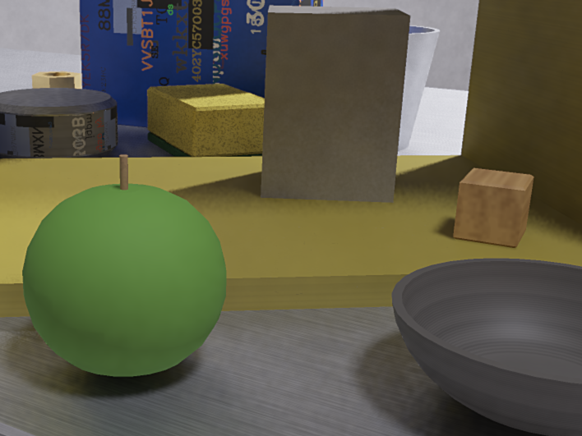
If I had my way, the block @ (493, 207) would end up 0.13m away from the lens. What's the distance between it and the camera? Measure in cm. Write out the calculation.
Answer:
Physical size ≈ 2.8 cm
Endpoints: (457, 201), (528, 212)
Size in pixels = sqrt((528 - 457)^2 + (212 - 201)^2) = 72 px
Focal length ≈ 860 px
Depth = focal length * physical size / size in pixels = 860 * 2.8 / 72 = 33.4 cm
